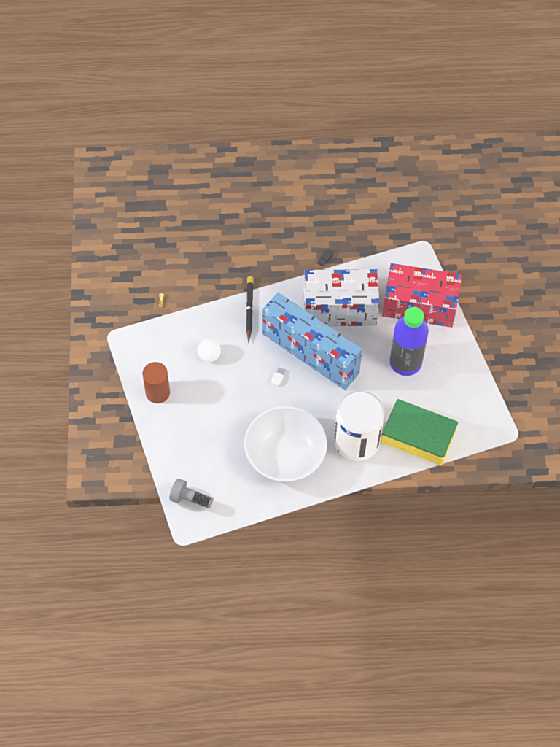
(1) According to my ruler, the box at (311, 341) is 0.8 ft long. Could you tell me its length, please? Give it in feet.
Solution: 0.8 ft.
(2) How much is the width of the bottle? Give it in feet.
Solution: 0.2 ft.
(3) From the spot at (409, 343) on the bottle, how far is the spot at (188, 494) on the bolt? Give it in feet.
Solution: 1.8 ft.
